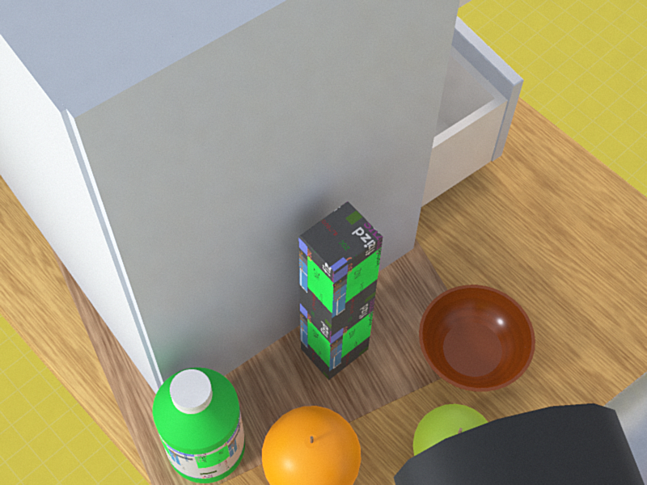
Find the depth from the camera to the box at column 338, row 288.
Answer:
752 millimeters.
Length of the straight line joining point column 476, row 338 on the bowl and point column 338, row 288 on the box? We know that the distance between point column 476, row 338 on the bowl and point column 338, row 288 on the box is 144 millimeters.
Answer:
144 millimeters.
